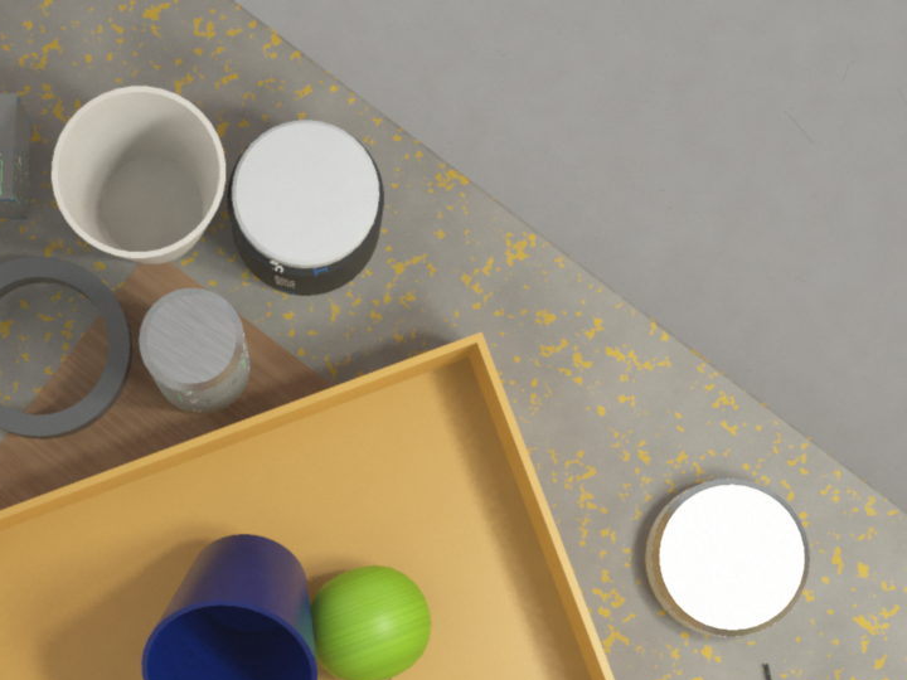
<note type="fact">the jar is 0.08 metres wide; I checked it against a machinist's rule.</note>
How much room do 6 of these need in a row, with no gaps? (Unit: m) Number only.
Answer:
0.48
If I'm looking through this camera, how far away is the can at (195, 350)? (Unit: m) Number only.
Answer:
1.31
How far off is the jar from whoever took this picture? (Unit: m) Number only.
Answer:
1.35
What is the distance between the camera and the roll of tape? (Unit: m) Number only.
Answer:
1.43
